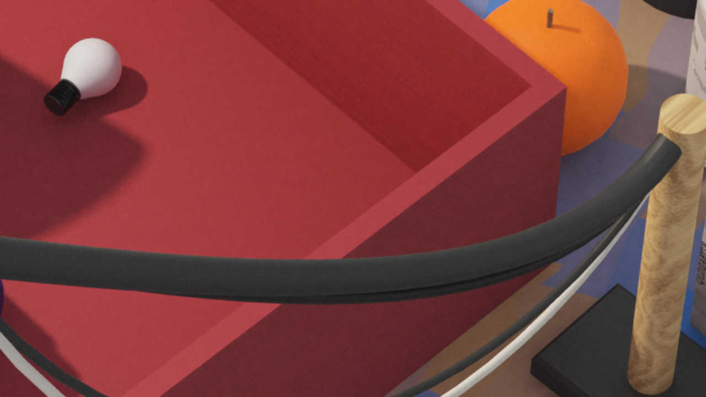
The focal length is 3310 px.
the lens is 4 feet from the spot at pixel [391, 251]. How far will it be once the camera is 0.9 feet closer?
3.1 feet.

